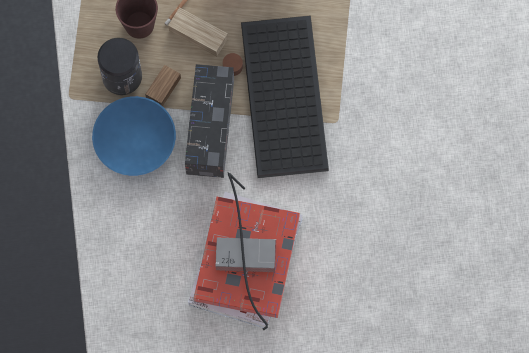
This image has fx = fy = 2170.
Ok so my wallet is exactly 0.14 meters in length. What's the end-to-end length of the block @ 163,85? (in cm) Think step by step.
Distance ≈ 396.2 cm
Opposite edges: (153, 100), (173, 69)
Apparent size = √((173 - 153)² + (100 - 69)²) = 37 px
Actual size = distance · apparent size / focal length = 396.2 · 37 / 2170 = 6.8 cm
